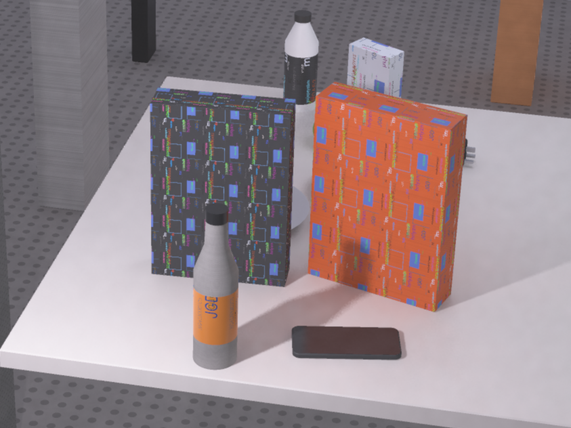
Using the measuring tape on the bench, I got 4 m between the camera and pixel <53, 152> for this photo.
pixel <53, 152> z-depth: 4 m
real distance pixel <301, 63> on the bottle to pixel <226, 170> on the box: 0.5 m
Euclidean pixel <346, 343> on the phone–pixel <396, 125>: 0.3 m
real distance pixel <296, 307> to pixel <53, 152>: 2 m
